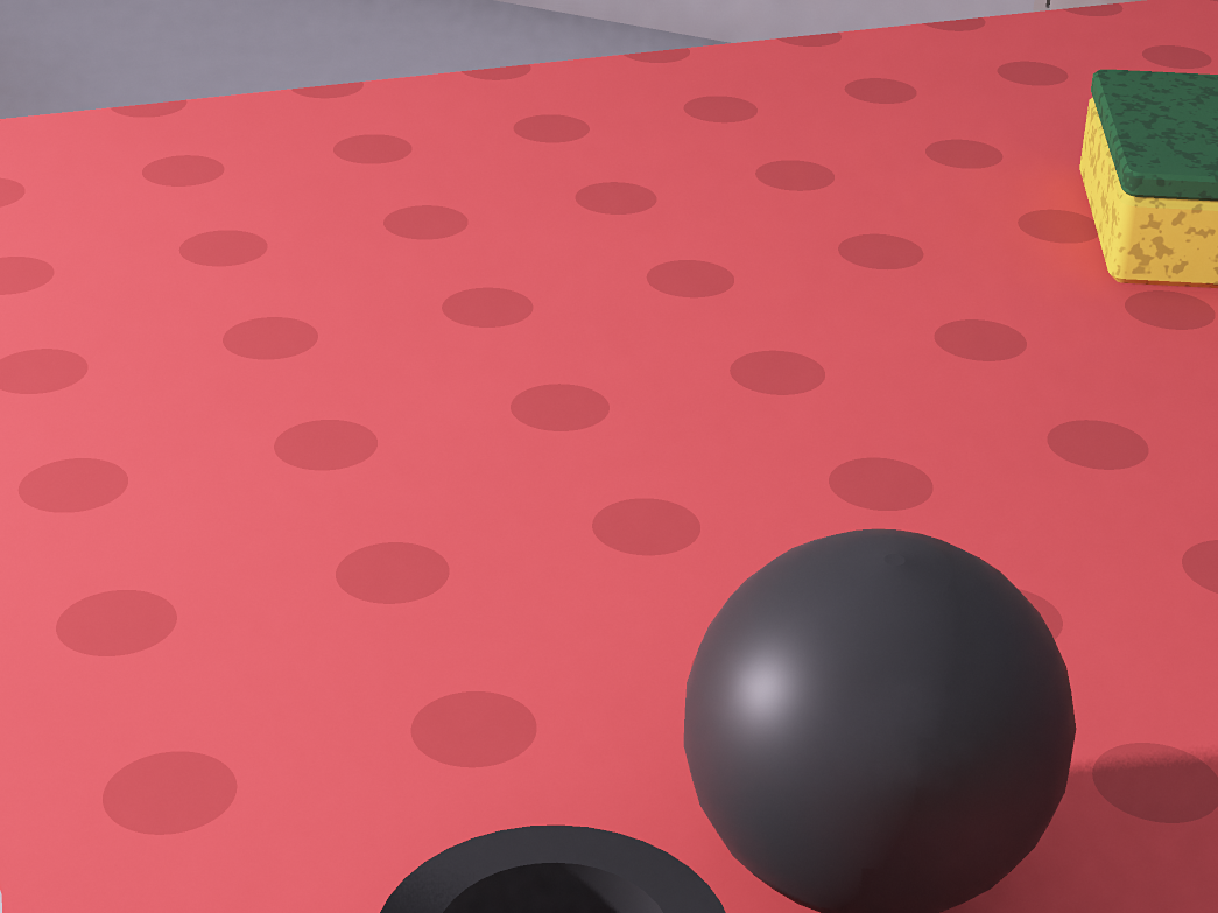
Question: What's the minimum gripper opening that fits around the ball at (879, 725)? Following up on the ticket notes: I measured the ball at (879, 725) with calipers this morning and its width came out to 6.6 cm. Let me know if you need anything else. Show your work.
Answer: Real span ≈ 6.6 cm (from the question)
No estimate is needed, so the answer is 6.6 cm.
